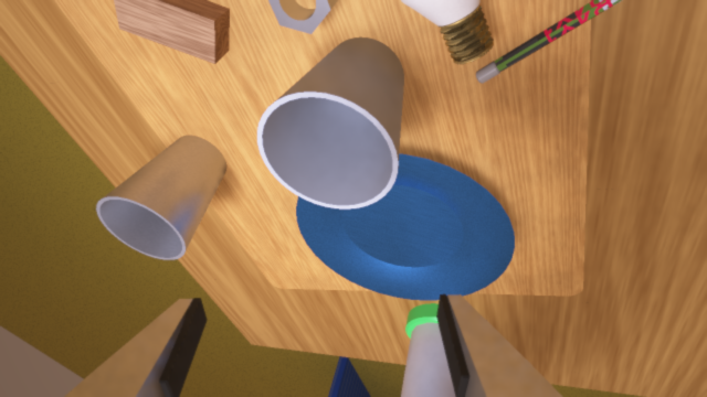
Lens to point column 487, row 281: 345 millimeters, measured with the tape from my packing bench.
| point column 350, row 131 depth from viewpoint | 257 millimeters |
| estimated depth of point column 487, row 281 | 345 millimeters |
